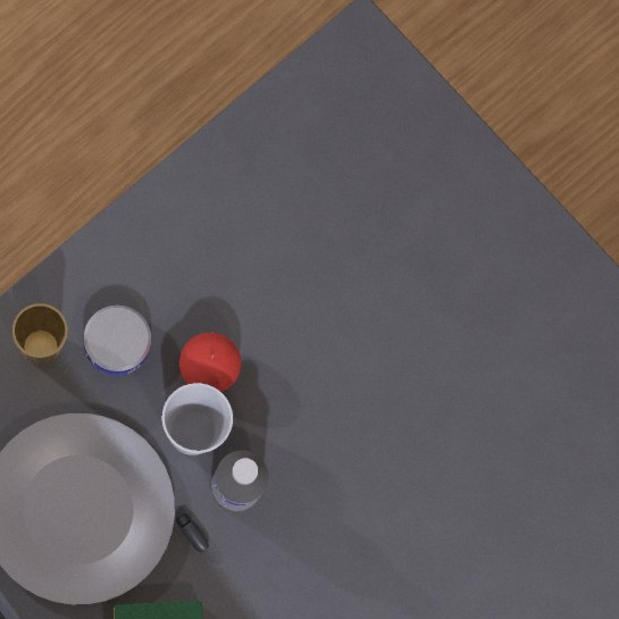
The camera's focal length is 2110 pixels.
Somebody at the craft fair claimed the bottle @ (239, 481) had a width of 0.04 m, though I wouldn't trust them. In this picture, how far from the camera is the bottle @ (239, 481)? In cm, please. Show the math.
True size ~ 6.1 cm
Opposite edges: (218, 467), (260, 495)
Size in pixels = sqrt((260 - 218)**2 + (495 - 467)**2) = 50 px
Depth = focal length * true size / size in pixels = 2110 * 6.1 / 50 = 257.4 cm
